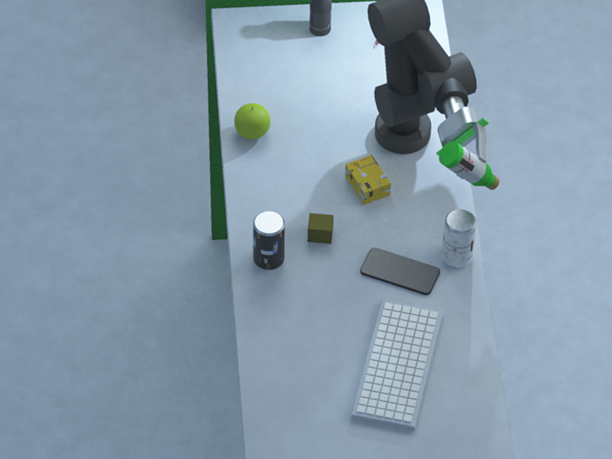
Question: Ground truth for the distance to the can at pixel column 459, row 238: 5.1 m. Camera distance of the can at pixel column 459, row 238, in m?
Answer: 5.1

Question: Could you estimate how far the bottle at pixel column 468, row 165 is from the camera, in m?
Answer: 5.05

